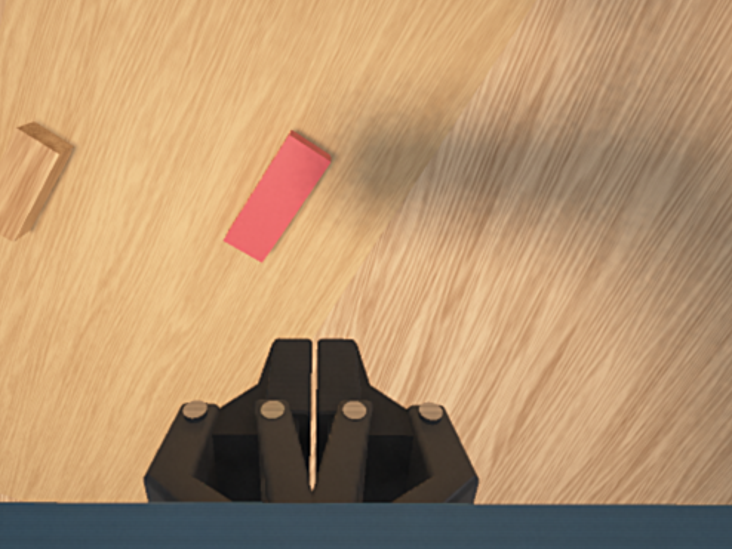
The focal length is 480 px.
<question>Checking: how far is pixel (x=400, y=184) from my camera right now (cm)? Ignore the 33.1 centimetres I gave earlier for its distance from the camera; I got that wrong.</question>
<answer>32.1 centimetres</answer>
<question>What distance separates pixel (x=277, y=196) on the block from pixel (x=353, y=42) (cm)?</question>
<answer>10.3 centimetres</answer>
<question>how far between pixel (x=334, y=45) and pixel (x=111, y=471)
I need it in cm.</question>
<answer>41.1 centimetres</answer>
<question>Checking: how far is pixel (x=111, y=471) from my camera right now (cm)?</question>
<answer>43.1 centimetres</answer>
